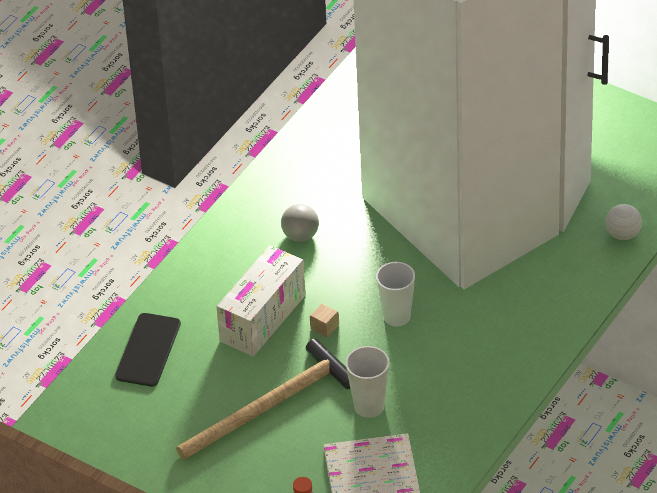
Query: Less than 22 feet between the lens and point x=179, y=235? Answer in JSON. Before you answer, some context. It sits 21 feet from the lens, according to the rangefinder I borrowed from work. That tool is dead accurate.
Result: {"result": true}
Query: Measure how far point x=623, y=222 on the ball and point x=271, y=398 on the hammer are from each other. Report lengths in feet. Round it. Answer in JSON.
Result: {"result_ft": 2}
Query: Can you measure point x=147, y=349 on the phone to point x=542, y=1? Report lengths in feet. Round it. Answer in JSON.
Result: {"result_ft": 3}
